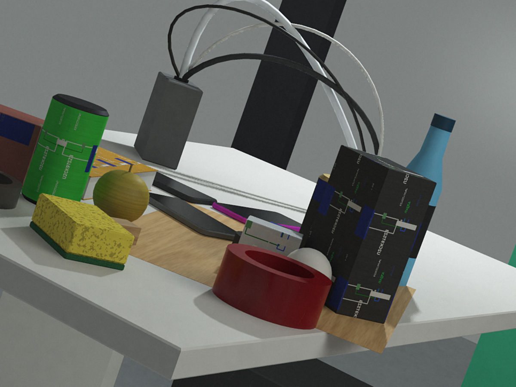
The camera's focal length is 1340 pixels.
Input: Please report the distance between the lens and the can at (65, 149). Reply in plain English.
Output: Approximately 1.47 m.
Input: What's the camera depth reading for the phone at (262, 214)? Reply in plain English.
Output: It's about 1.92 m away.
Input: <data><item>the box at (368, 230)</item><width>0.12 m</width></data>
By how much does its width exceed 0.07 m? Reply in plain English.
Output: That would be 0.05 m.
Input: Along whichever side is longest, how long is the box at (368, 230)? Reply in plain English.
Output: 0.18 m end to end.
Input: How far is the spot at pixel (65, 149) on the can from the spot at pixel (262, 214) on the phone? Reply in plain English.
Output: It comes to 0.49 m.
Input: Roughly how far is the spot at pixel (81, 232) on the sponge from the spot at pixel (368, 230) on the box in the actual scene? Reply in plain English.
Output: 0.33 m
